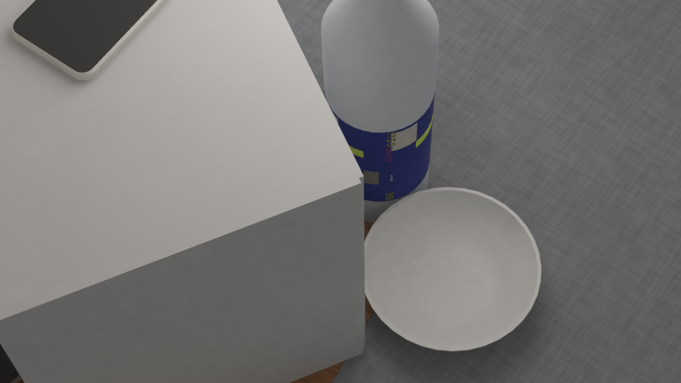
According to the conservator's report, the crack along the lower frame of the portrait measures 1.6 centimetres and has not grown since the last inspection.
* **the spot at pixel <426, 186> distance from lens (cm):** 123.1
